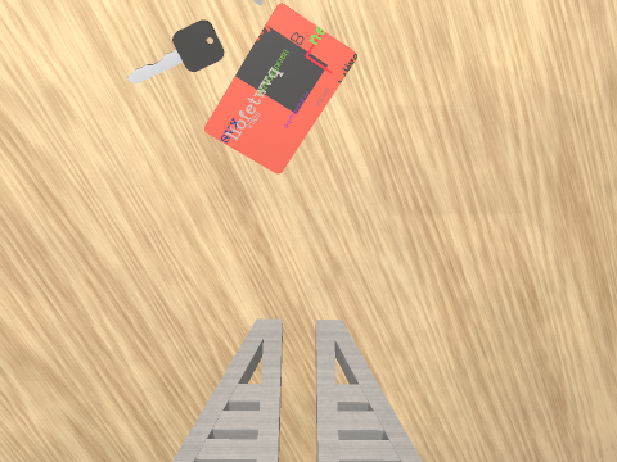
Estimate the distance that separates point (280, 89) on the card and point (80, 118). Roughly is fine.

Around 12 centimetres, point to point.

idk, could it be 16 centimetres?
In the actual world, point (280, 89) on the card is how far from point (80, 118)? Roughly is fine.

Estimated: 12 centimetres.

